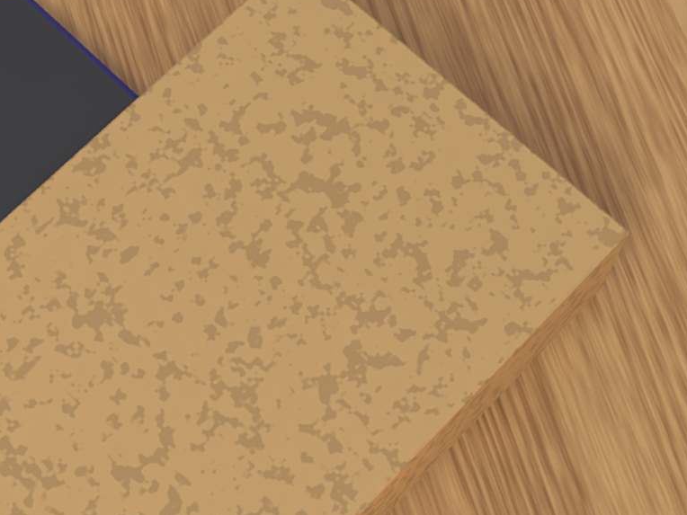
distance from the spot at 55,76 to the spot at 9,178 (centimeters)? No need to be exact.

3

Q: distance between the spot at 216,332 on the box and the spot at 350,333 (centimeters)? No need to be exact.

3

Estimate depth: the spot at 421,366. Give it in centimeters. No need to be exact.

44

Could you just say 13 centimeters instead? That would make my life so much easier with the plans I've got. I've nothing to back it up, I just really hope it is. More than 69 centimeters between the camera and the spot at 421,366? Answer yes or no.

No.

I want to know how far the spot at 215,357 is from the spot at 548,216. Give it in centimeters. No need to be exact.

9

